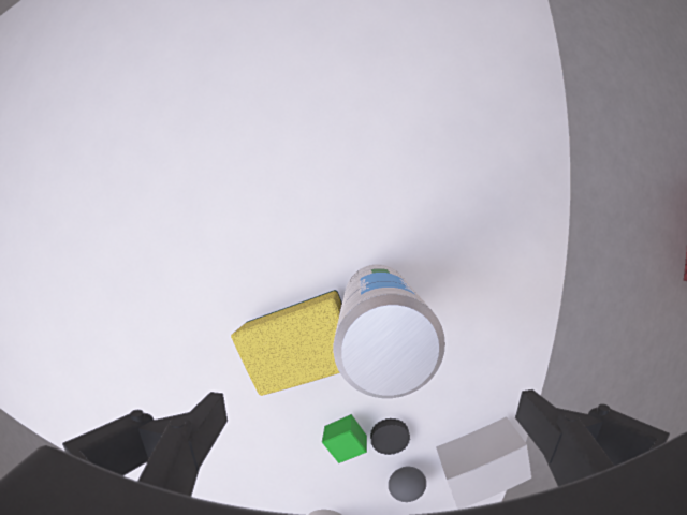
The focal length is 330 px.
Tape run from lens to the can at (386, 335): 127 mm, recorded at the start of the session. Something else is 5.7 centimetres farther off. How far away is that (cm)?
18.4
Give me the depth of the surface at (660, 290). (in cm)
99.6
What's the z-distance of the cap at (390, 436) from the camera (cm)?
24.5
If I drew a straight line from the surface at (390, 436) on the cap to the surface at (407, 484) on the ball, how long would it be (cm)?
4.9
